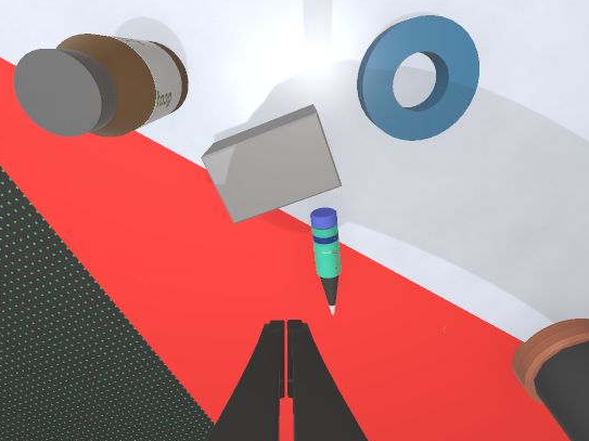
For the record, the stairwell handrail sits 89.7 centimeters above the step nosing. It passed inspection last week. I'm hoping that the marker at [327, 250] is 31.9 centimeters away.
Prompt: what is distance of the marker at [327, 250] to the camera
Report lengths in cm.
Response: roughly 24.5 centimeters

